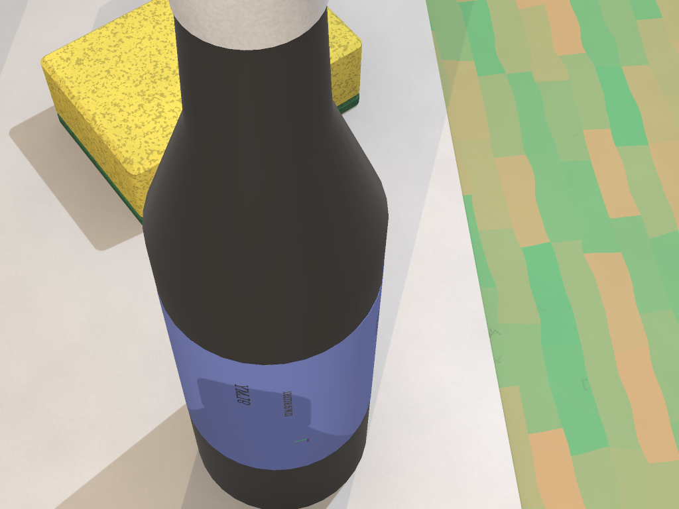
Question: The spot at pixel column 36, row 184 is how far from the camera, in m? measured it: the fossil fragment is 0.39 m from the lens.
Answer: It's about 0.44 m away.

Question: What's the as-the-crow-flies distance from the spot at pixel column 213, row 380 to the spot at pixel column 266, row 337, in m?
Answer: Looks like 0.04 m.

